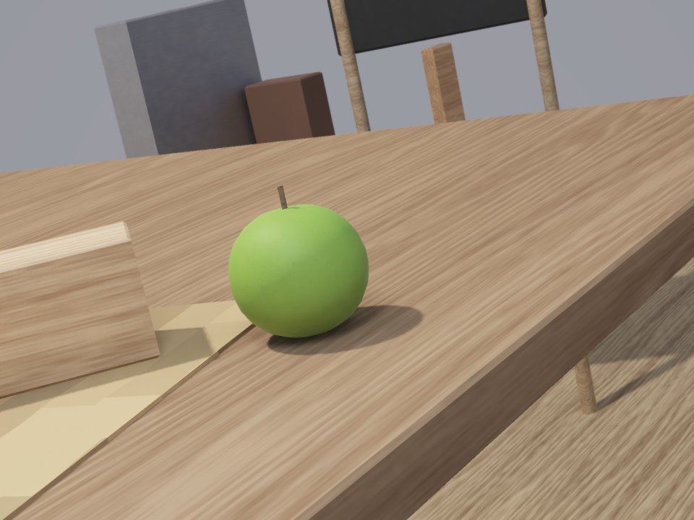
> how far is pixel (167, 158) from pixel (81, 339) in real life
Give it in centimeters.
72
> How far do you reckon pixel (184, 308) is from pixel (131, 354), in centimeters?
8.5
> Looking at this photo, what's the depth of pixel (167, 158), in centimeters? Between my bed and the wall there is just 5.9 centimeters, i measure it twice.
124.7
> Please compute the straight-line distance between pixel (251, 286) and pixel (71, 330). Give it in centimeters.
8.5
